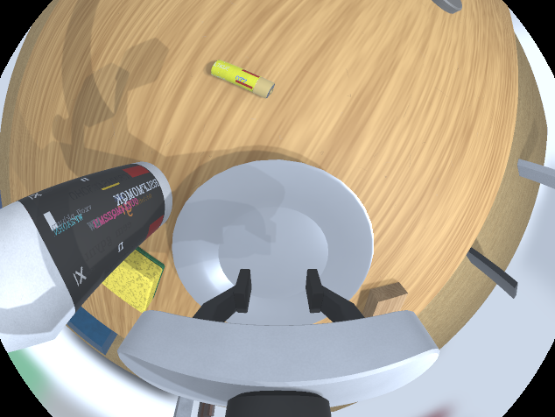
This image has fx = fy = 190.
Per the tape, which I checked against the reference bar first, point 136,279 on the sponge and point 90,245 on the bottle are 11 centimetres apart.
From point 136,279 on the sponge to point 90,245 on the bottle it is 11 centimetres.
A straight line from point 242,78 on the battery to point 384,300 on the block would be 25 centimetres long.
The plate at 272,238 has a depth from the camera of 16 centimetres.
